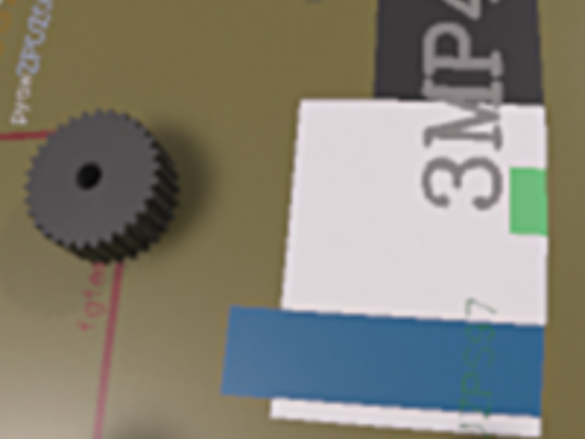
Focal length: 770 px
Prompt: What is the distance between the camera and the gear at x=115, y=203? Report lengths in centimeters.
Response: 16.8 centimetres

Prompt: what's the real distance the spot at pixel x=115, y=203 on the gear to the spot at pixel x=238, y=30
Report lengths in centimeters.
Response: 5.8 centimetres

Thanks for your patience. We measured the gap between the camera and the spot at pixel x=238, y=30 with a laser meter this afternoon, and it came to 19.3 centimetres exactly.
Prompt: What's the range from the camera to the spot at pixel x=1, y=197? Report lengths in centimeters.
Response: 19.1 centimetres

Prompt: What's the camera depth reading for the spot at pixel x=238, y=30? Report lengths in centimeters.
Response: 19.3 centimetres

